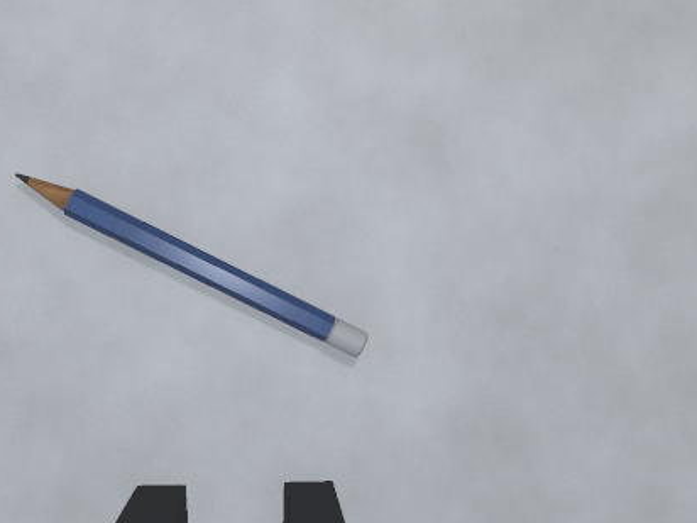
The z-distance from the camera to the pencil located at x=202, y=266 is 27.9 cm.
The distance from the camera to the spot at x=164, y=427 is 29 cm.
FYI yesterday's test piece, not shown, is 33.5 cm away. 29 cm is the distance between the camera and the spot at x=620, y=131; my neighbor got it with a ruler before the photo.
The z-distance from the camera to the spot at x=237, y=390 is 28 cm.
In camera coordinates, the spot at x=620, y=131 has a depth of 29 cm.
